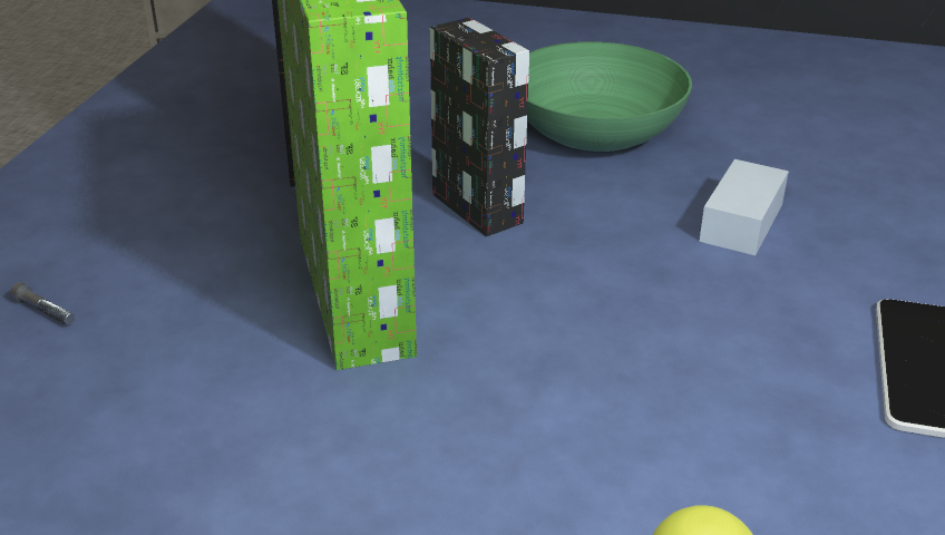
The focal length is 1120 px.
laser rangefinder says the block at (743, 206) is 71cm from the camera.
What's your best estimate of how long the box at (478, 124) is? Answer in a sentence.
The true length of the box at (478, 124), not its pixel size, is 13.2cm.

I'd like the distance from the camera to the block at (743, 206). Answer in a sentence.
The distance from the camera to the block at (743, 206) is 71cm.

